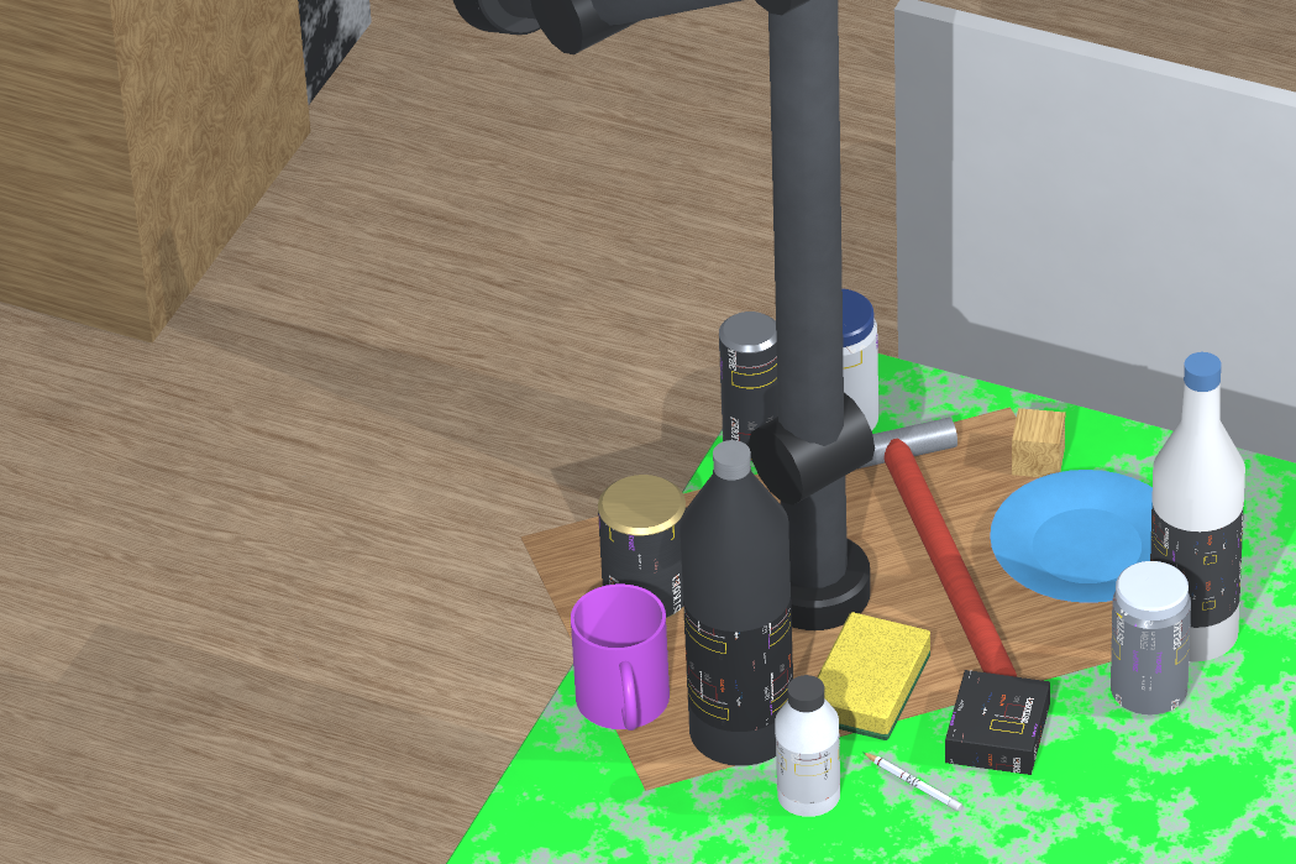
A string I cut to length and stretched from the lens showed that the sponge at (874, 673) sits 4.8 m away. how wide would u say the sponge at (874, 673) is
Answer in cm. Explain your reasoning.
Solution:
Distance from the camera = 480.0 cm (from the question)
Endpoints: (830, 653), (911, 693)
Size in pixels = sqrt((911 - 830)**2 + (693 - 653)**2) = 90 px
Focal length ~ 5930 px
Real size = distance from the camera * size in pixels / focal length = 480.0 * 90 / 5930 = 7.3 cm
